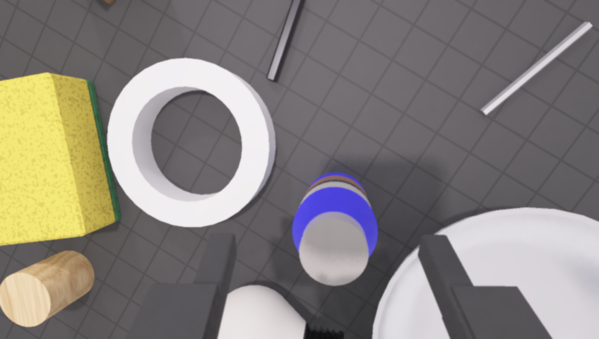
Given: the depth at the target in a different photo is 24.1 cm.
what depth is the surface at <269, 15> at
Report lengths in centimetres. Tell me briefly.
The surface at <269, 15> sits about 23.6 cm away.
